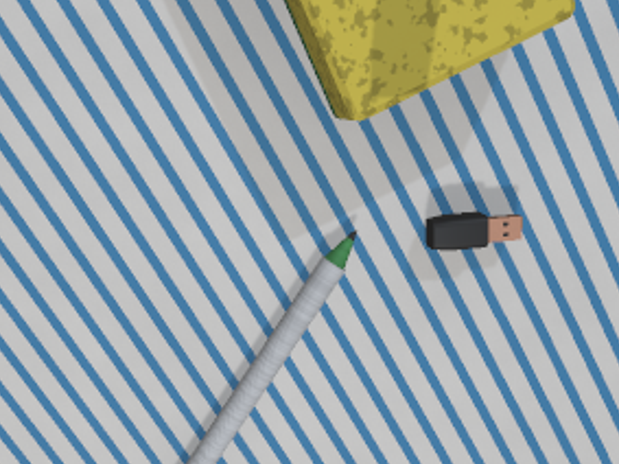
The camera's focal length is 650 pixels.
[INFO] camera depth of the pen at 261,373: 22.6 cm.
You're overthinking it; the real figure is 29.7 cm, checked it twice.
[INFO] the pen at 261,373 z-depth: 29.7 cm.
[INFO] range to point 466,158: 30.2 cm.
